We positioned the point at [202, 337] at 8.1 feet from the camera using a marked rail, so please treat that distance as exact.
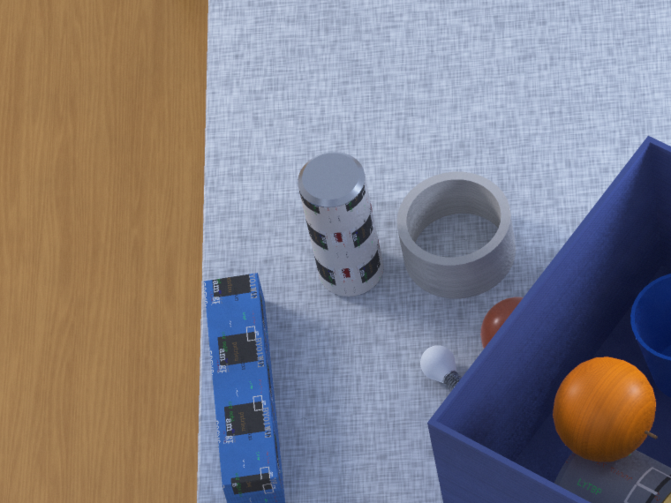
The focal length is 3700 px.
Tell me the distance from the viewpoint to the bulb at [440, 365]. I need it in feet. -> 7.9
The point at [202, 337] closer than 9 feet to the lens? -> yes
